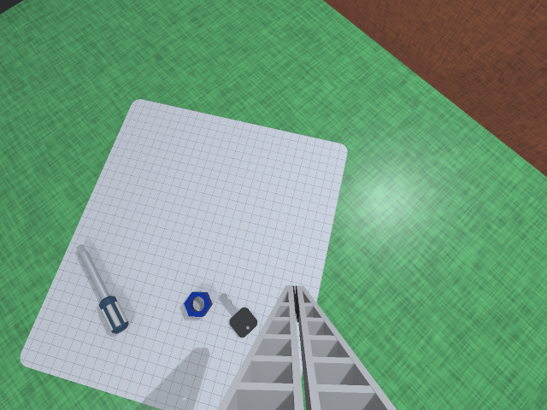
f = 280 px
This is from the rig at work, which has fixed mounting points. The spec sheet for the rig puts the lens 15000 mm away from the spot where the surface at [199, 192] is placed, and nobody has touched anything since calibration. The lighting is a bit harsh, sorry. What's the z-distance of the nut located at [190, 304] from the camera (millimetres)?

315 mm.

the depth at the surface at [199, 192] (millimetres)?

About 361 mm, going by the photo. Is 15000 mm a typo?

